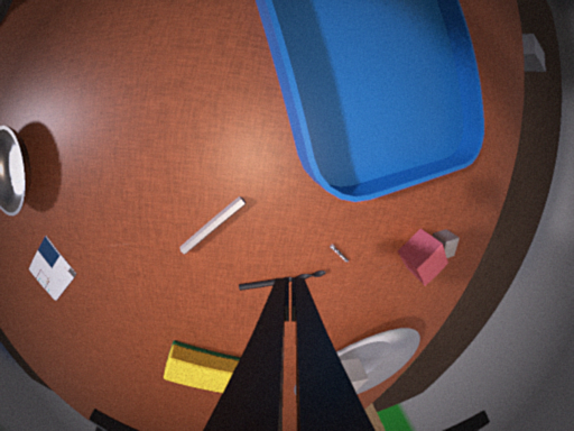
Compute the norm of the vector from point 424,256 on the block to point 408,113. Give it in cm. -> 13 centimeters
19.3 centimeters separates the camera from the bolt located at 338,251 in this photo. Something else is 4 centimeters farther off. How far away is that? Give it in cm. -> 23.3 centimeters
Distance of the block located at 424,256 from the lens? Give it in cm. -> 18.4 centimeters
